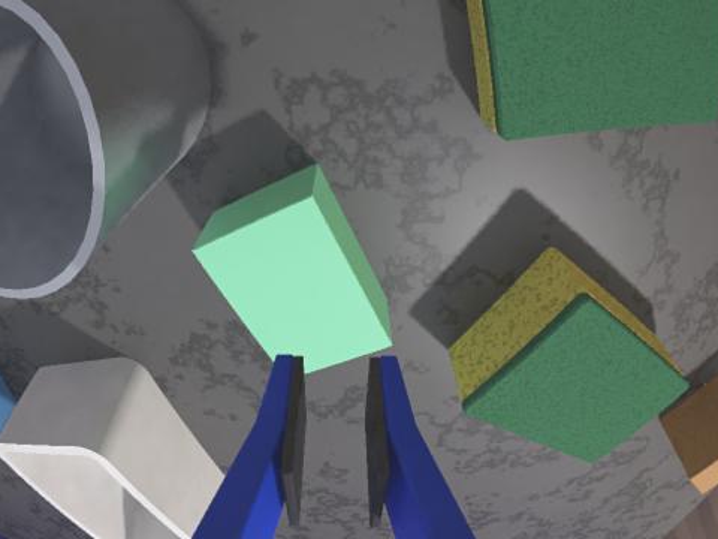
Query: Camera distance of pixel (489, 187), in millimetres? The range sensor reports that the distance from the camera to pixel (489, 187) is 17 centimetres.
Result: 170
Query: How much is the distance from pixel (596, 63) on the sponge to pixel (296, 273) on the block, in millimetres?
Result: 124
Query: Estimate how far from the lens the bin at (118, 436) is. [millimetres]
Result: 183
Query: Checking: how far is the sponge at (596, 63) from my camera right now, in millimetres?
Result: 119
